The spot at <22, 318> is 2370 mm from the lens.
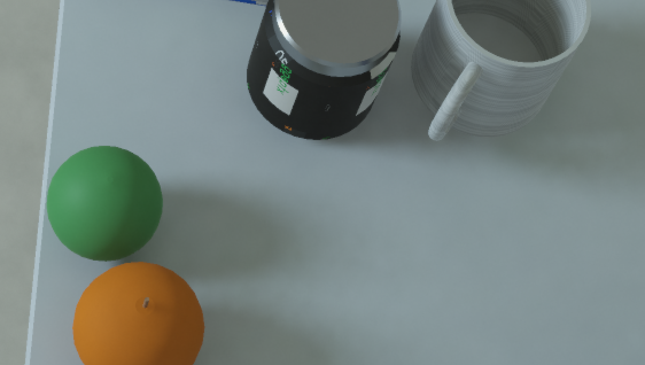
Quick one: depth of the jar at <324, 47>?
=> 1451 mm from the camera.
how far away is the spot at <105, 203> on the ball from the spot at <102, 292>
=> Straight line: 61 mm.
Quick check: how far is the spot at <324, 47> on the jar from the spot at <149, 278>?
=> I get 197 mm.
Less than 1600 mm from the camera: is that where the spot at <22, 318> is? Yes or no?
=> No
